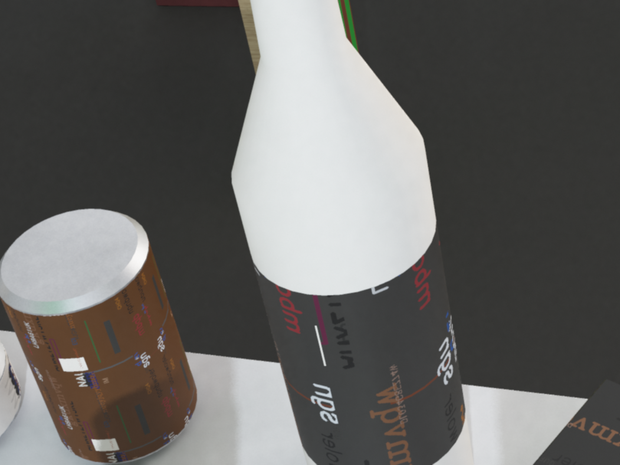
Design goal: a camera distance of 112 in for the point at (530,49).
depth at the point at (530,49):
93 in
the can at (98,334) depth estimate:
25 in
